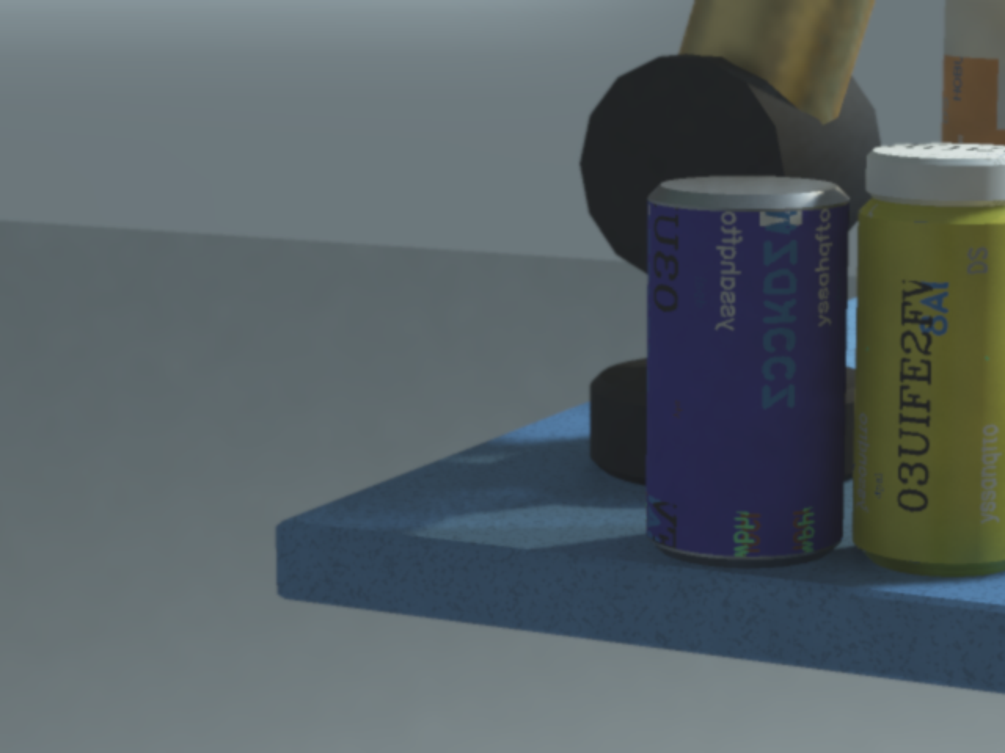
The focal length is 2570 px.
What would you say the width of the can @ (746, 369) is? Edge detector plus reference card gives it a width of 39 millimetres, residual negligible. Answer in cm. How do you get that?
Actual span ≈ 3.9 cm, as given
Answer: 3.9 cm
